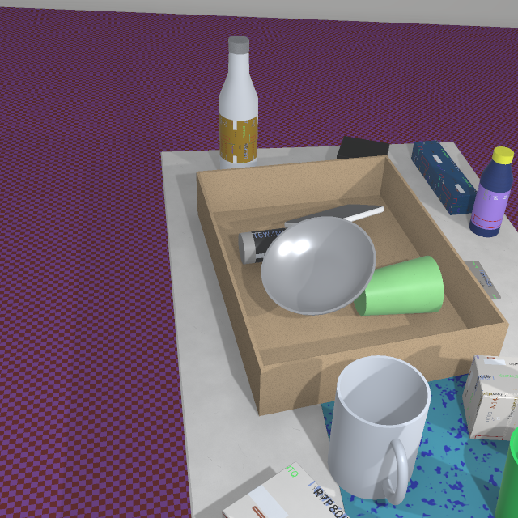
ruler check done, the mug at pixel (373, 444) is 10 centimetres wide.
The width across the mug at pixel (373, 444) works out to 10 centimetres.
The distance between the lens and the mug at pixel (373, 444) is 77.1 centimetres.
